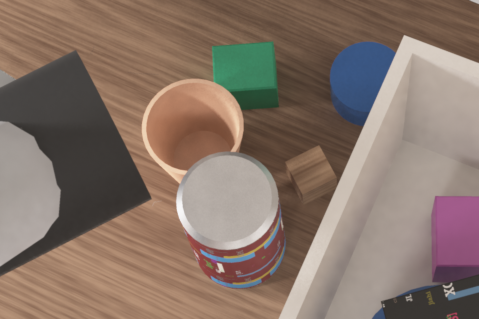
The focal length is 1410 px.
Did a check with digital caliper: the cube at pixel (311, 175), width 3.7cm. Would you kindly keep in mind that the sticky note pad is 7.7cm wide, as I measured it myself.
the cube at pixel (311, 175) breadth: 3.7cm
